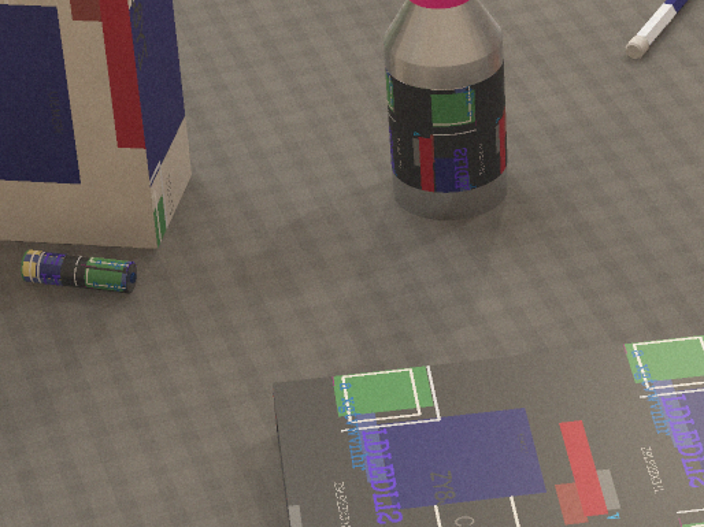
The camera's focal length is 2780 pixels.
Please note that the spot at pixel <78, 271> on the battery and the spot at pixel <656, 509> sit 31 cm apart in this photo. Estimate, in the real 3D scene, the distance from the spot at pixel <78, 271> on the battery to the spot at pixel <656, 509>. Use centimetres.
31 cm
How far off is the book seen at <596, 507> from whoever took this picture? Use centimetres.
About 103.9 cm
